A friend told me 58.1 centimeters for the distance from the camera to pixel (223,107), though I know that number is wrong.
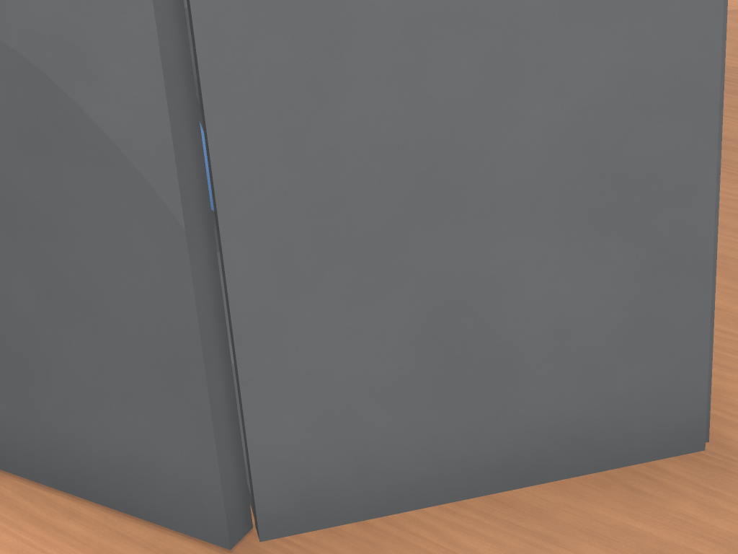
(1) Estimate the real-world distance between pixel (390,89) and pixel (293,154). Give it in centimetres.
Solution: It's about 3.6 cm.
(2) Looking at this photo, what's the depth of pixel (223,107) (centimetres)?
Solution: Pixel (223,107) sits about 49.2 cm away.
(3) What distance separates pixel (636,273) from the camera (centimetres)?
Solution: 55.7 cm.
